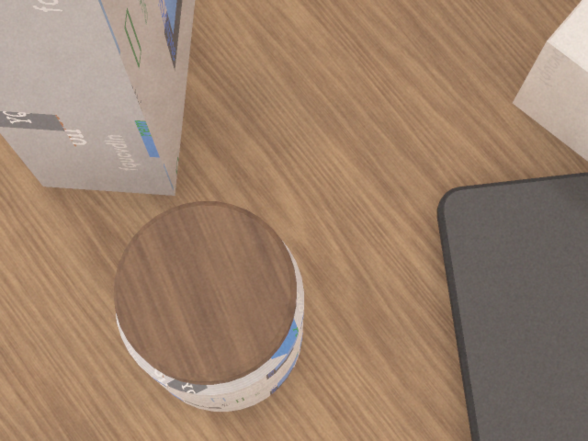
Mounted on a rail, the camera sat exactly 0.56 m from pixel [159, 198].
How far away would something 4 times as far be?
2.24 m
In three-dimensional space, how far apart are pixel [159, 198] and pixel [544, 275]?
approximately 0.2 m
